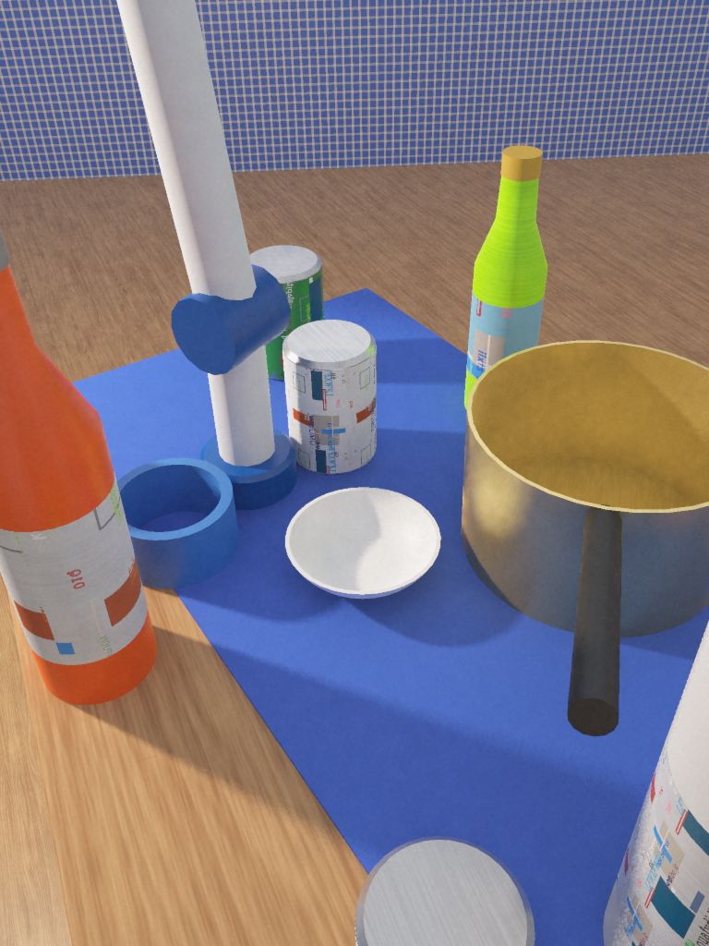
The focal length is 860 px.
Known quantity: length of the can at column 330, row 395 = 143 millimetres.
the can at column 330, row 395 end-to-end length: 143 millimetres
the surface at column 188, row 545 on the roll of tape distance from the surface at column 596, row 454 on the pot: 393 millimetres
